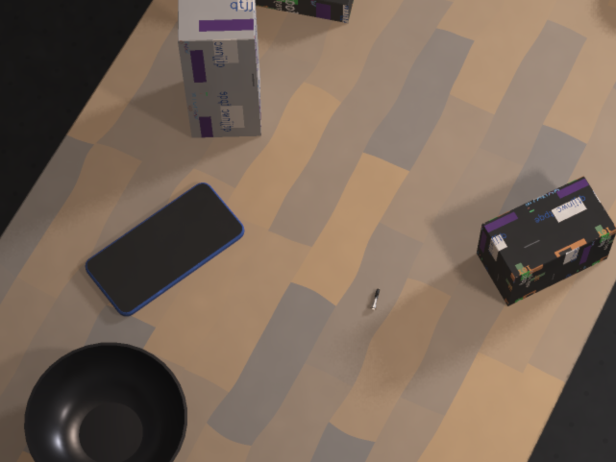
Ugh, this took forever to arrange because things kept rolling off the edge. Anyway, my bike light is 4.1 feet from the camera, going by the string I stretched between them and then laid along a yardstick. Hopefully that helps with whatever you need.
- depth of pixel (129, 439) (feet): 6
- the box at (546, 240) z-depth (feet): 6
